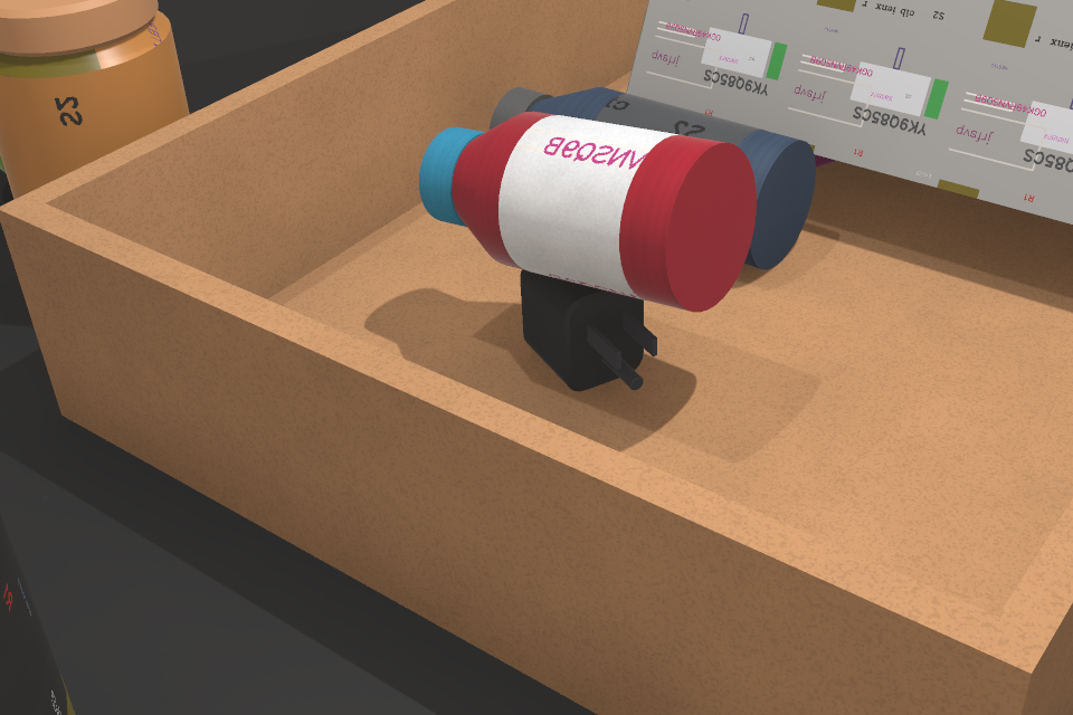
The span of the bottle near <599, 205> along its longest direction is 10.3 centimeters.
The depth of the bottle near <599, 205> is 36.3 centimeters.
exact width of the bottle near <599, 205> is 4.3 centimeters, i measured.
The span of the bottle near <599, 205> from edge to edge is 4.3 centimeters.
